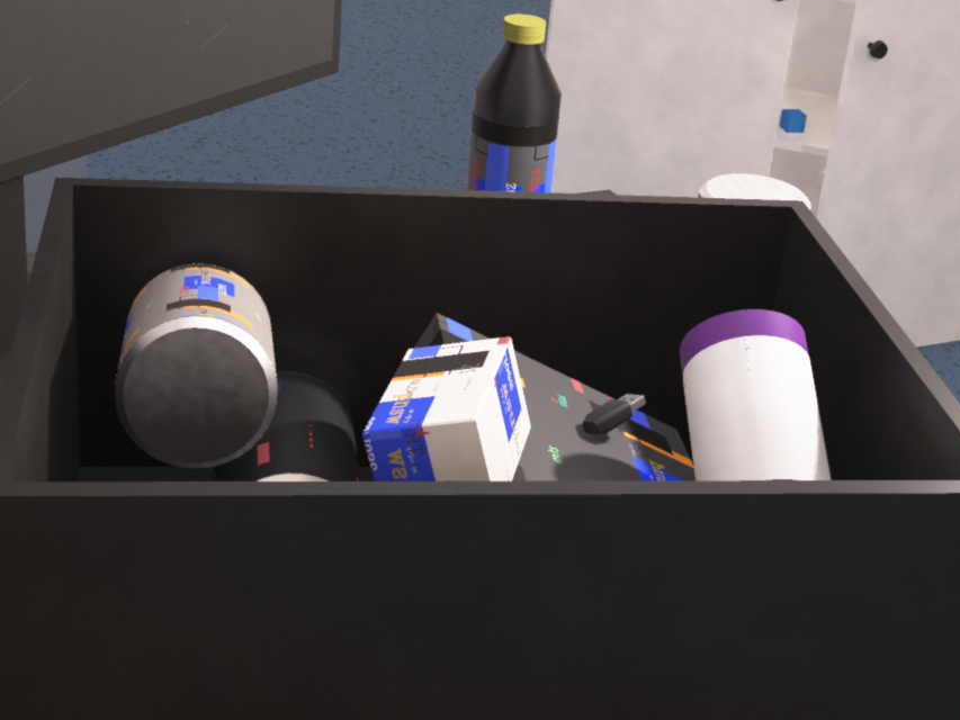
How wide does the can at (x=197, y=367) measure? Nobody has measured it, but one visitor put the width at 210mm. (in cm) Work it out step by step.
Depth ≈ 76.7 cm
Edges: (118, 365), (274, 365)
Apparent size = 274 − 118 = 156 px
Focal length ≈ 1670 px
Physical size = depth × apparent size ÷ focal length = 76.7 × 156 ÷ 1670 = 7.2 cm
